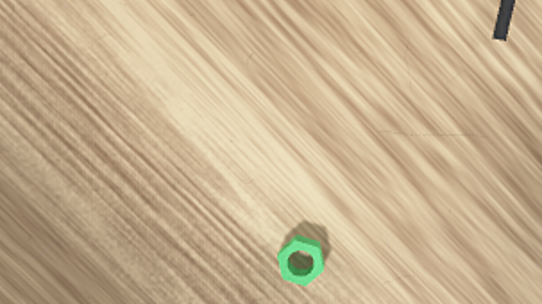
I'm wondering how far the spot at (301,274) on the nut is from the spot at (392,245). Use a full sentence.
Measured in 3D, the distance from the spot at (301,274) on the nut to the spot at (392,245) is 3.7 centimeters.
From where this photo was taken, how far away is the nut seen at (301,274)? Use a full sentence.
Relative to the camera, the nut seen at (301,274) sits at a depth of 25.4 centimeters.
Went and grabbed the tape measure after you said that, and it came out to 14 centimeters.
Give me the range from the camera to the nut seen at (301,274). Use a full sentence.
The distance from the camera to the nut seen at (301,274) is 14 centimeters.
